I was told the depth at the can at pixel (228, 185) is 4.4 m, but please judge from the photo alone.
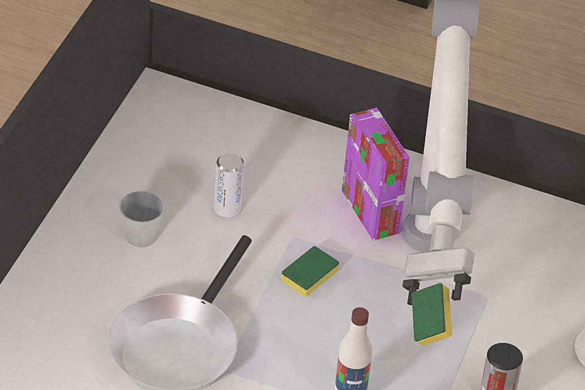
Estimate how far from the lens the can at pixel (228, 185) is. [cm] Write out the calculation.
True size ≈ 5.1 cm
Edges: (215, 184), (241, 186)
Apparent size = √((241 - 215)² + (186 - 184)²) = 26 px
Focal length ≈ 2400 px
Distance = focal length · true size / apparent size = 2400 · 5.1 / 26 = 470.8 cm
